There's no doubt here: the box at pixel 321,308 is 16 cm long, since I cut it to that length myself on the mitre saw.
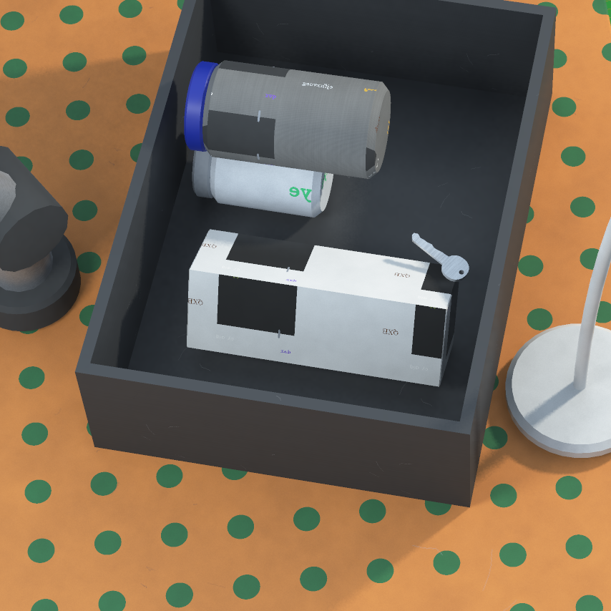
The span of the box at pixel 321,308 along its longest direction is 16 cm.
